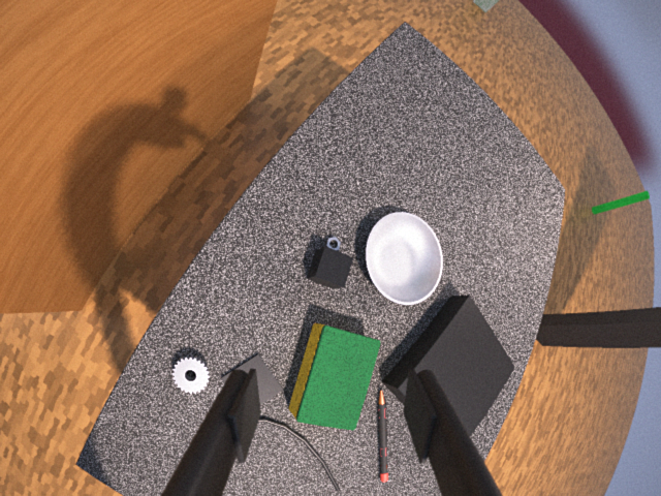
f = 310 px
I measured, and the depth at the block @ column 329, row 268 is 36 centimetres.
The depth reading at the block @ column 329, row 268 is 36 centimetres.
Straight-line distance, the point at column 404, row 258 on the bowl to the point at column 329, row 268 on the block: 13 centimetres.
